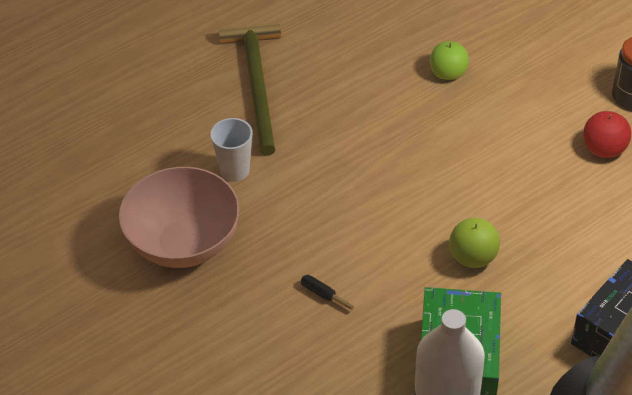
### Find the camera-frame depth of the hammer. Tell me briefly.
Roughly 2.52 m.

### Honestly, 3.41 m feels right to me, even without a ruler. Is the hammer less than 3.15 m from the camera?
Yes

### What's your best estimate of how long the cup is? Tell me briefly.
0.1 m or so.

